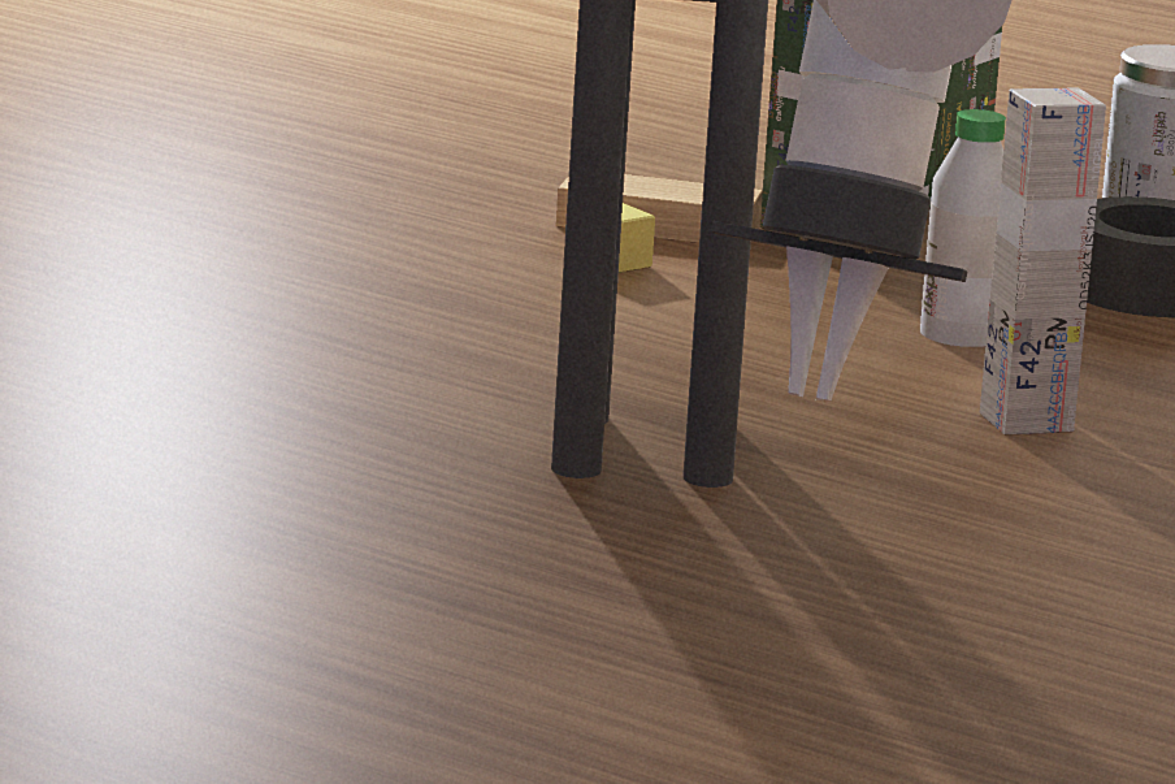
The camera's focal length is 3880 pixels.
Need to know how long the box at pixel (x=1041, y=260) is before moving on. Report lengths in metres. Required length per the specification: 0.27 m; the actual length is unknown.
0.2 m.

